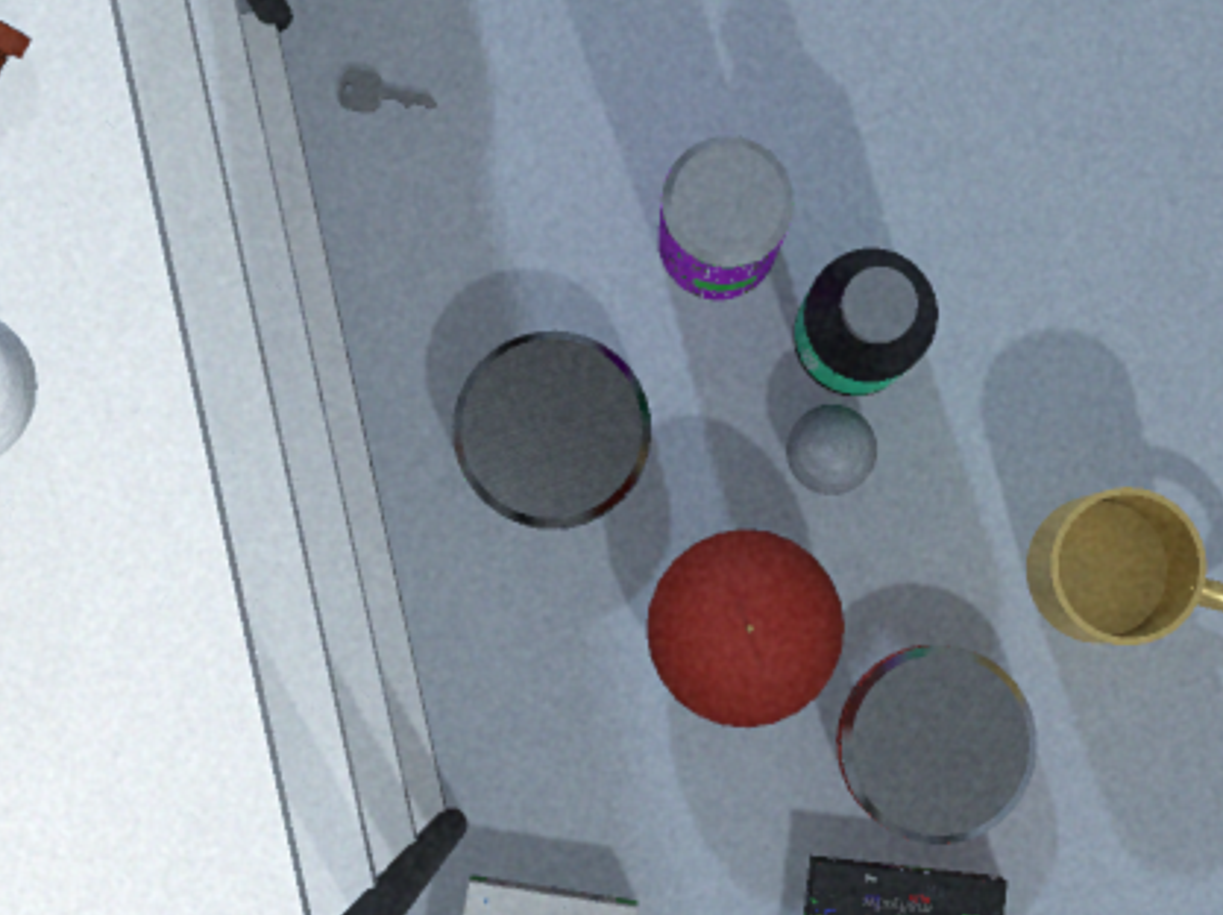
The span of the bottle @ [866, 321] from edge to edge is 2 in.
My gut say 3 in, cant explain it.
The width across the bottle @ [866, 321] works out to 2 in.
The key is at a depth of 51 in.
